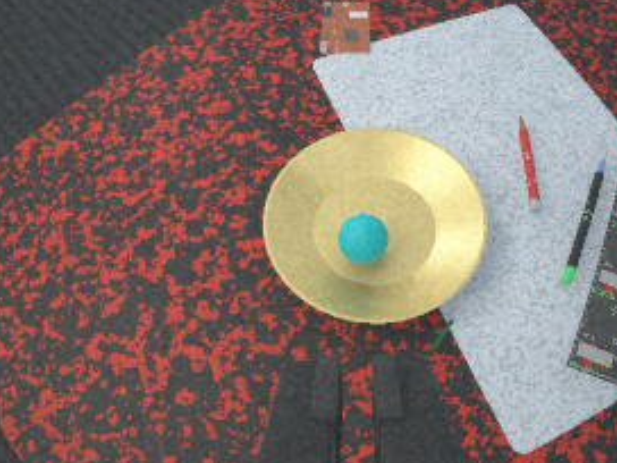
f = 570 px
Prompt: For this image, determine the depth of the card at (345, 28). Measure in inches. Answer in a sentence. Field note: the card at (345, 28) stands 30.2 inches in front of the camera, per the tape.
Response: The answer is 30.2 inches.

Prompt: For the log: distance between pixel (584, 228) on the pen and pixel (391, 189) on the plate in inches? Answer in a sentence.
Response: I get 8.7 inches.

